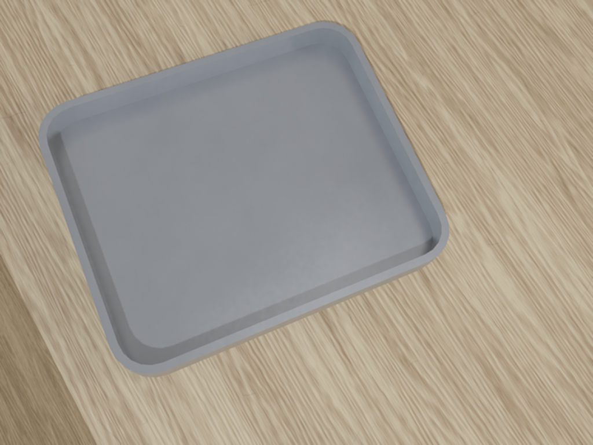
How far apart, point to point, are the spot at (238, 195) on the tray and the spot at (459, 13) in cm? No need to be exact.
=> 24 centimeters
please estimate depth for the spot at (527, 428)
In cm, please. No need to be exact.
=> 45 centimeters
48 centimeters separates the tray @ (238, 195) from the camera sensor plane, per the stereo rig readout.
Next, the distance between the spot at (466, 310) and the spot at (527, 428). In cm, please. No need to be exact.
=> 9 centimeters
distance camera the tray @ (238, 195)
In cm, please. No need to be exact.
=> 48 centimeters
